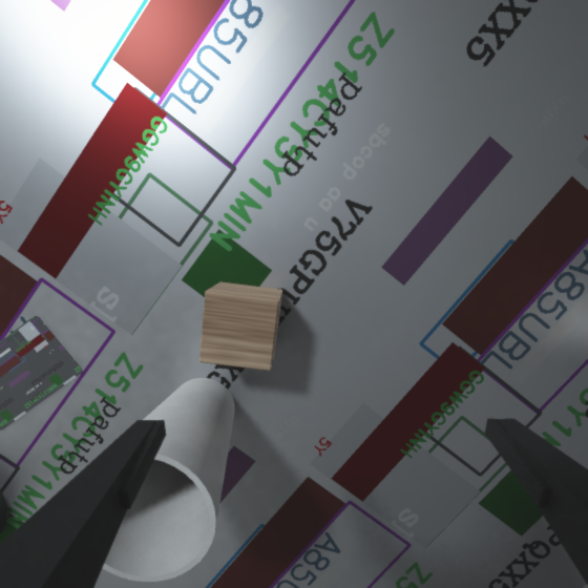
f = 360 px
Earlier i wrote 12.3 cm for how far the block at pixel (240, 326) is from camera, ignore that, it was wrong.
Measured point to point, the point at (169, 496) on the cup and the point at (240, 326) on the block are 11.2 cm apart.
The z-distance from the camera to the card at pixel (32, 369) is 27.5 cm.
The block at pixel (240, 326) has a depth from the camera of 22.1 cm.
